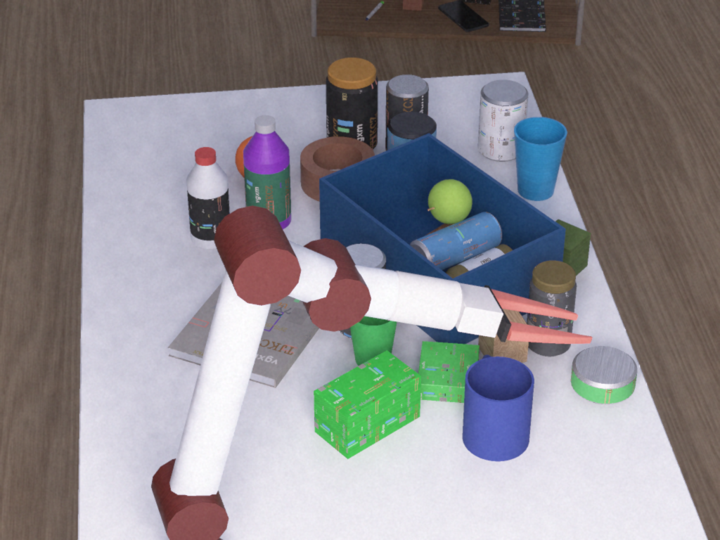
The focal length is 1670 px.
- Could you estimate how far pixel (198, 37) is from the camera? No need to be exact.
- 4.3 m
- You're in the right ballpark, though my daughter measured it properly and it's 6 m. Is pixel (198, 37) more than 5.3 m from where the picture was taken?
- Yes
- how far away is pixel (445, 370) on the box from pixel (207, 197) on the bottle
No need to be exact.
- 0.6 m
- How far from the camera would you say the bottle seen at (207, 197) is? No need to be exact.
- 3.3 m
